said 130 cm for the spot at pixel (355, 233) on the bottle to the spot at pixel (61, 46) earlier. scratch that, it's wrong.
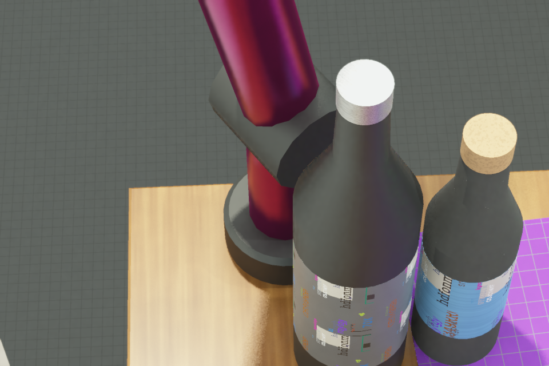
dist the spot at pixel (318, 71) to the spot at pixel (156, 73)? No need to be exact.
141 cm
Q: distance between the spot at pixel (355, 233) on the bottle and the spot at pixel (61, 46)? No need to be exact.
159 cm
